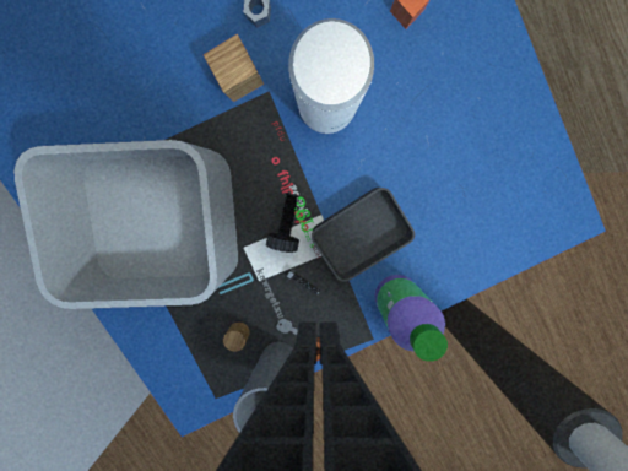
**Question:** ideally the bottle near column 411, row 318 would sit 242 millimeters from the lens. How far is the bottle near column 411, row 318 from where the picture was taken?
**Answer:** Approximately 289 millimeters.

